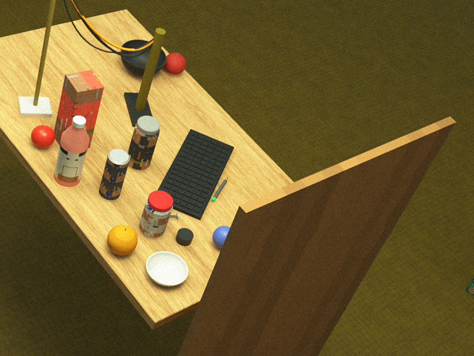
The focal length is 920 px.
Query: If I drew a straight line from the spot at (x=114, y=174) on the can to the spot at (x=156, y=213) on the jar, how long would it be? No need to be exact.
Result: They're about 14 cm apart.
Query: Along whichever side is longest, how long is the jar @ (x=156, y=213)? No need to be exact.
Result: Roughly 12 cm at its longest.
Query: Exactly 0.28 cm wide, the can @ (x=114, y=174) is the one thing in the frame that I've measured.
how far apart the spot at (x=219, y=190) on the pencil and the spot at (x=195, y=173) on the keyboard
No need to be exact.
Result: approx 8 cm
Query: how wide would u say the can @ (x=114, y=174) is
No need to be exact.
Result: About 5 cm, going by the photo. Is 0.28 cm a typo?
